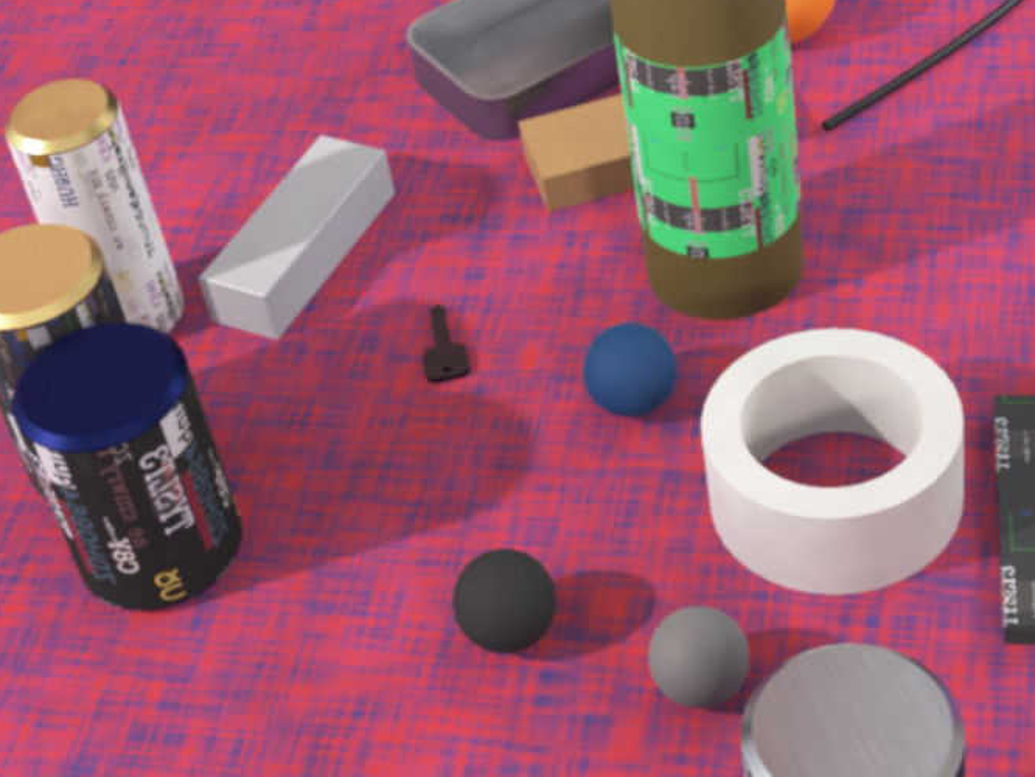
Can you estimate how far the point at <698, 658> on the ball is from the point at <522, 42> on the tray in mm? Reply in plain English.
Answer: About 462 mm.
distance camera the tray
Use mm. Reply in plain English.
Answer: Its depth is about 1216 mm.
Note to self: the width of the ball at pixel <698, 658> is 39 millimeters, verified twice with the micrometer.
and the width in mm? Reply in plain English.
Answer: 39 mm wide.
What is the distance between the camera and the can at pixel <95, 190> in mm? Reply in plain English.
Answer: 1017 mm.
